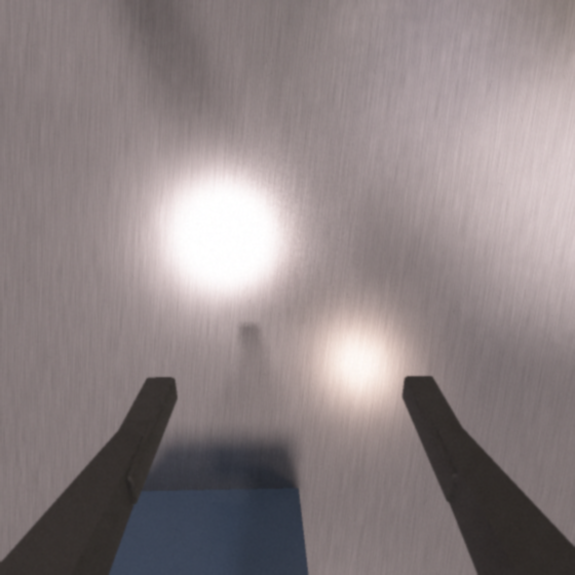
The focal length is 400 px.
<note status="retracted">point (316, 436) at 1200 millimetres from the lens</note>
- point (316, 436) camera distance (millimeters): 299
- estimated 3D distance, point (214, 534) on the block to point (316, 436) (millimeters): 94
